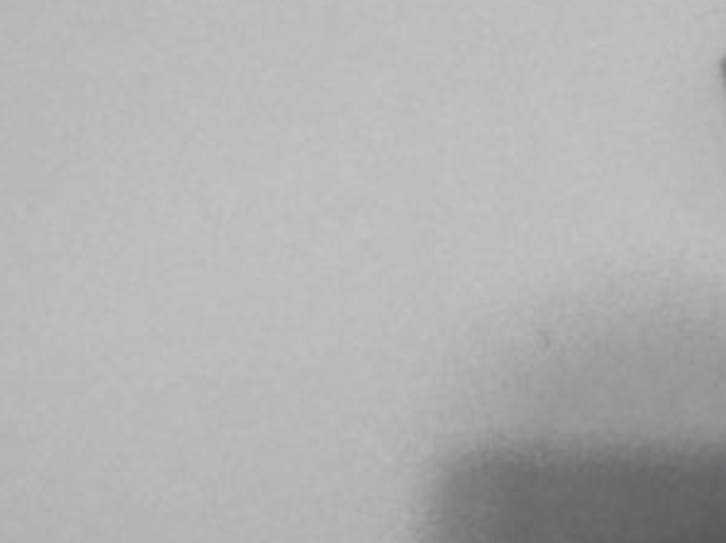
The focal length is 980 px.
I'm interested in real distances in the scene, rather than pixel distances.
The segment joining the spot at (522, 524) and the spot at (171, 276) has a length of 55 mm.
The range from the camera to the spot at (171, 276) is 132 mm.
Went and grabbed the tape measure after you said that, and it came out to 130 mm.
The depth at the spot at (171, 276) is 130 mm.
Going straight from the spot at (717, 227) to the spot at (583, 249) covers 18 mm.
